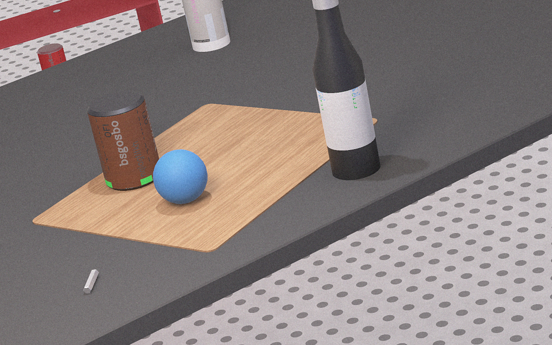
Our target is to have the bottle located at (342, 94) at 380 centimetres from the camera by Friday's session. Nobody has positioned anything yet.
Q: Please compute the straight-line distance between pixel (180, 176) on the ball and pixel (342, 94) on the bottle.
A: 22 centimetres
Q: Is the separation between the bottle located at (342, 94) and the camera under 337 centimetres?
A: yes
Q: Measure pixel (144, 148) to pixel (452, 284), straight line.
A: 158 centimetres
